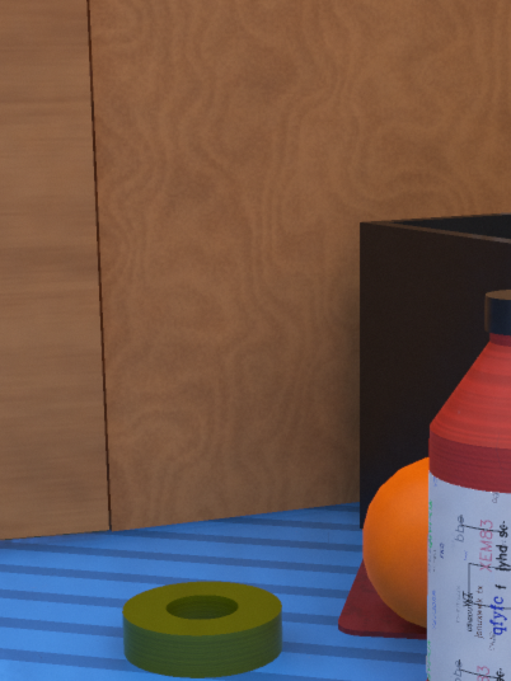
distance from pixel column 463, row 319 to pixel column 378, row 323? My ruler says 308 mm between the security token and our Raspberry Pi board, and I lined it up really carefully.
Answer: About 80 mm
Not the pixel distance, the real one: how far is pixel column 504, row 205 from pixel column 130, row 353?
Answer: About 238 mm
